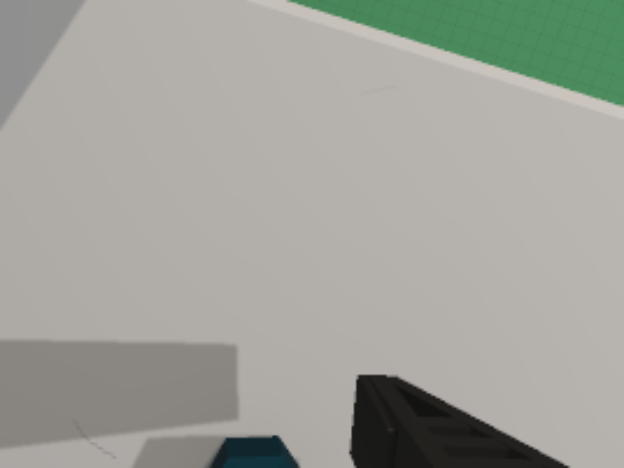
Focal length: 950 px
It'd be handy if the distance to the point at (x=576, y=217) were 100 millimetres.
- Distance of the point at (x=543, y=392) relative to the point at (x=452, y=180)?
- The Euclidean distance from the point at (x=452, y=180) to the point at (x=543, y=392) measures 41 millimetres.
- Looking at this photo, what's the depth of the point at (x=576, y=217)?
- The distance between the lens and the point at (x=576, y=217) is 166 millimetres.
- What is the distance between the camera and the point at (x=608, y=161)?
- The camera sees the point at (x=608, y=161) at a depth of 165 millimetres.
